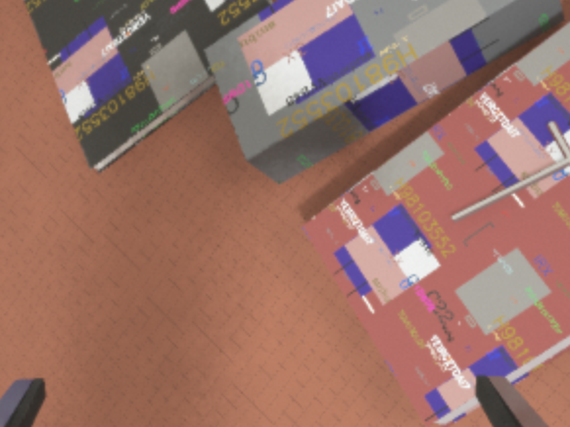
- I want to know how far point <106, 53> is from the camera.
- ~20.8 in
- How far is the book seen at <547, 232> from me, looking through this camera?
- ~13.7 in
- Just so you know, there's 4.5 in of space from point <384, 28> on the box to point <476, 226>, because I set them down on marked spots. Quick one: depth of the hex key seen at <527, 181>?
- ~14 in
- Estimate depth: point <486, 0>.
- ~15 in
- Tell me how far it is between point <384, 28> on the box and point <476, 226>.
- 4.5 in
